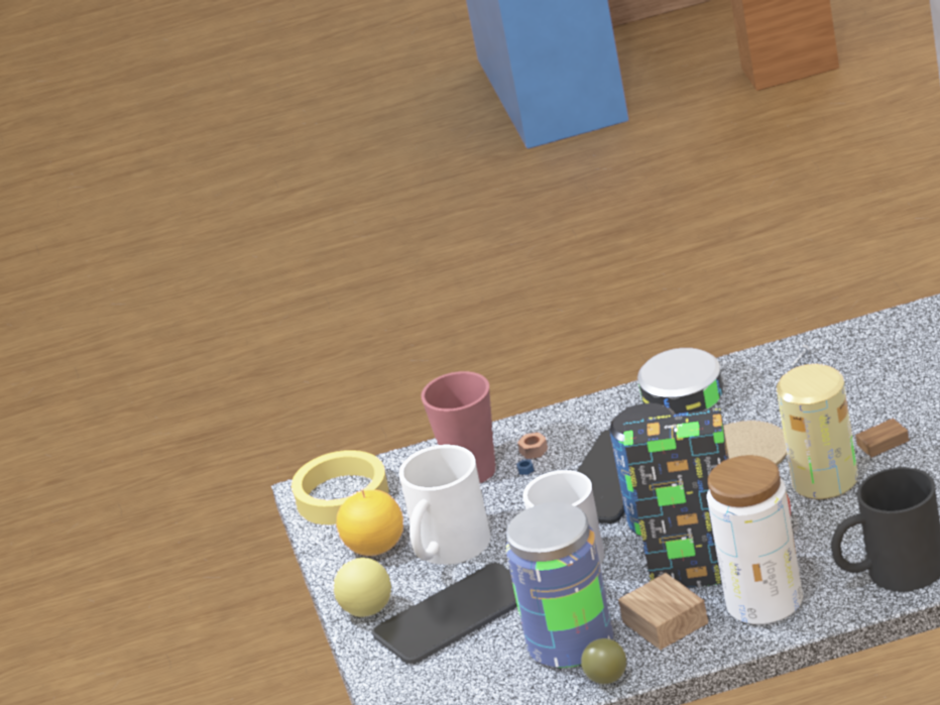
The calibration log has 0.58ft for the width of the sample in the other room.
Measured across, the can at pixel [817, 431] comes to 0.2ft.
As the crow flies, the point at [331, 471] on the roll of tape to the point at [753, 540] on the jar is 1.9ft.
